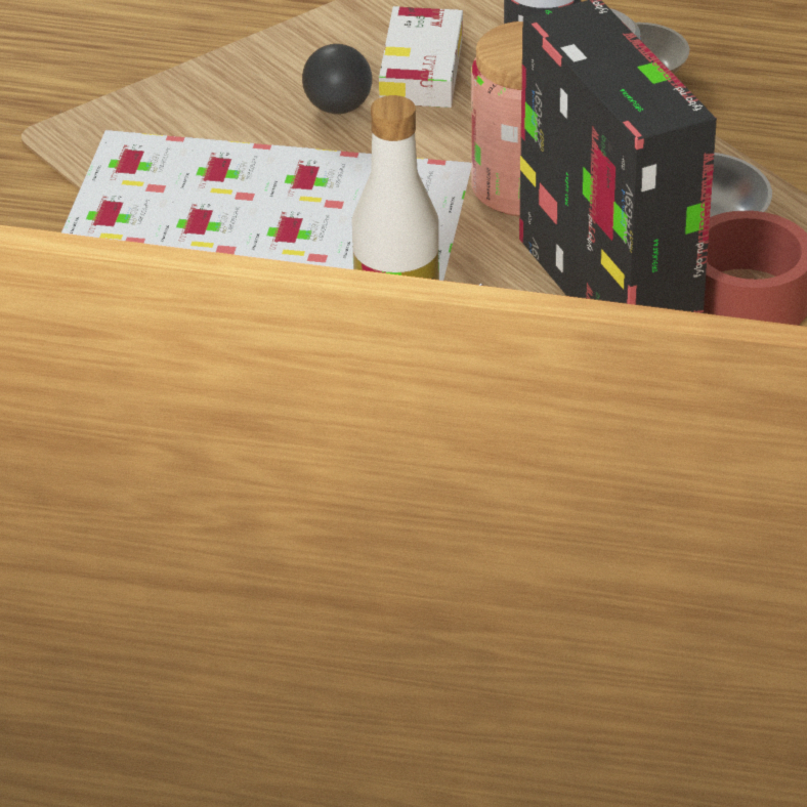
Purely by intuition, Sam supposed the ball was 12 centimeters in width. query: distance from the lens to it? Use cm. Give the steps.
Real size ≈ 5.5 cm
Endpoints: (302, 79), (371, 79)
Size in pixels = 371 - 302 = 69 px
Focal length ≈ 2820 px
Distance from the camera = focal length · real size / size in pixels = 2820 · 5.5 / 69 = 224.8 cm
